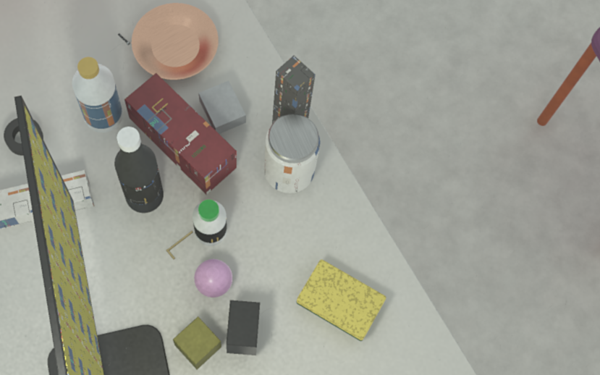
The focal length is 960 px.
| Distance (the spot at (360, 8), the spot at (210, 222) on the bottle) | 1.5 m |
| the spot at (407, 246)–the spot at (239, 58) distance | 1 m |
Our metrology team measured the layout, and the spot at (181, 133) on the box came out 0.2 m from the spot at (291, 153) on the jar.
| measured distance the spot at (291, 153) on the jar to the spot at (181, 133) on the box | 0.2 m |
